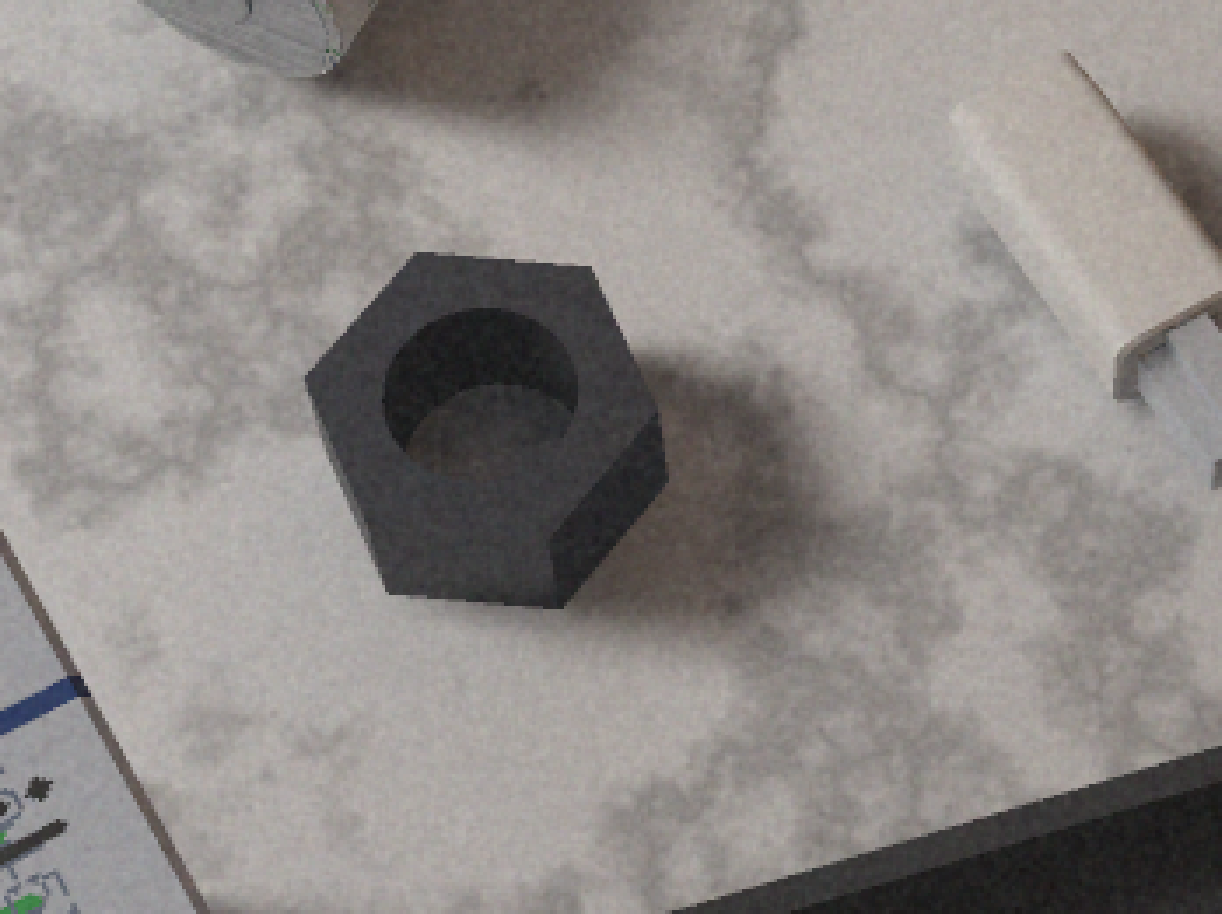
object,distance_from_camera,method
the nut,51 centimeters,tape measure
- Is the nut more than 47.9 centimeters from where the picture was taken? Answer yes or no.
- Yes
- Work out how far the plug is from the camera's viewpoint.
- 51 centimeters
